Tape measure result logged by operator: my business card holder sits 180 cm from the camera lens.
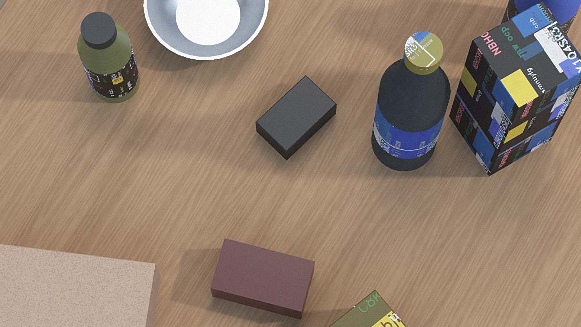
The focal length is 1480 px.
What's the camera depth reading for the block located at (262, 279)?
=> about 129.5 cm
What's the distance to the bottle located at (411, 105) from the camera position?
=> about 121.1 cm
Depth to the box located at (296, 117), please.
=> about 134.8 cm
